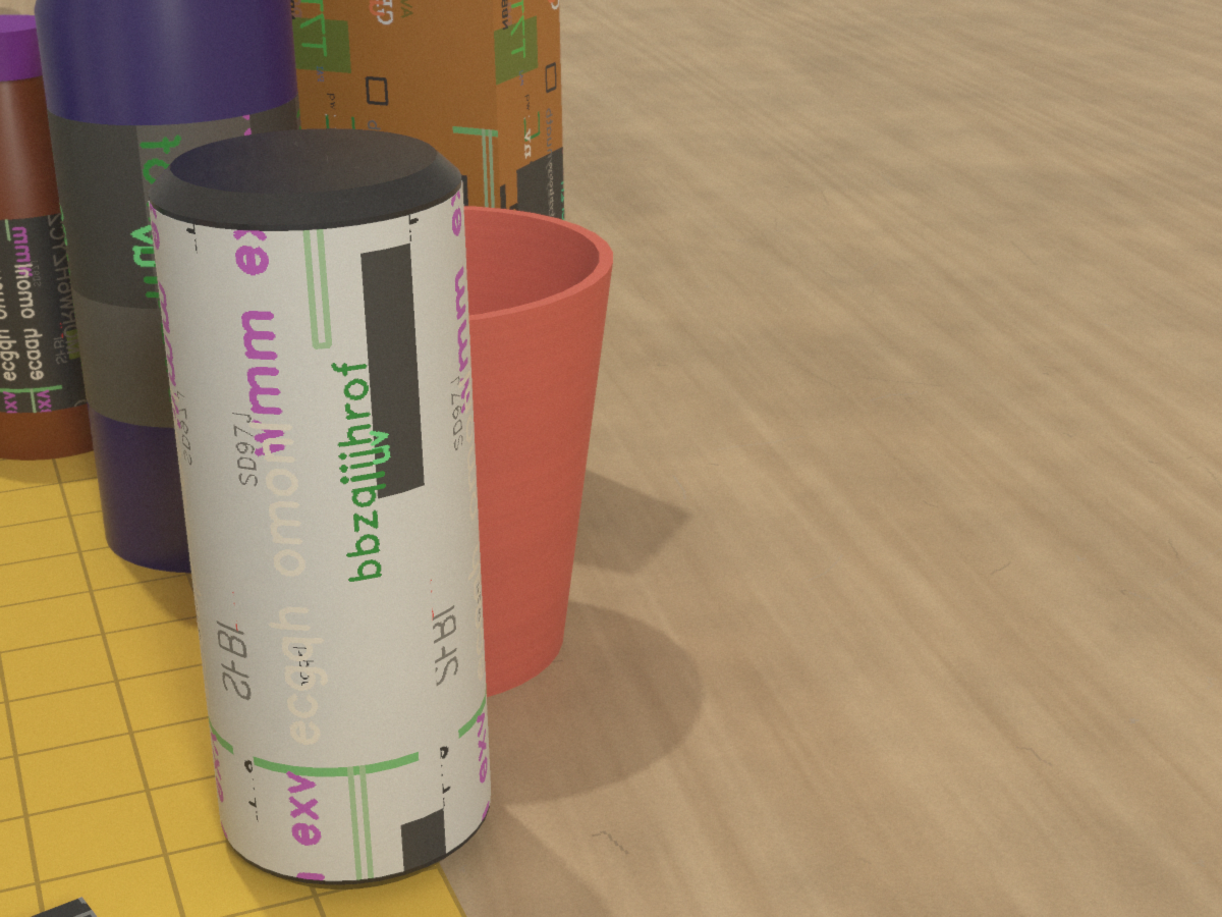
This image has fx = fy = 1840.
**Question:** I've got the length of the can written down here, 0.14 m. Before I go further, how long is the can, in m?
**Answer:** 0.14

